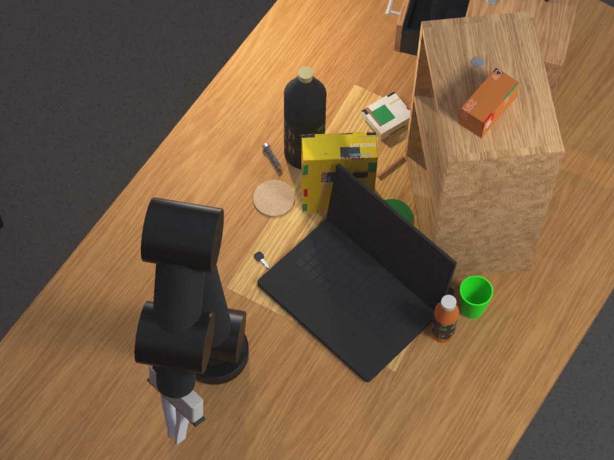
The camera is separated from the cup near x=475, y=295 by 3.32 m.
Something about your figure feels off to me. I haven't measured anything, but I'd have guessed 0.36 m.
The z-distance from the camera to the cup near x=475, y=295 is 3.32 m.
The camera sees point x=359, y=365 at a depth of 3.25 m.
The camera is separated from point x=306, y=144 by 3.25 m.
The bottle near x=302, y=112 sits 3.27 m from the camera.
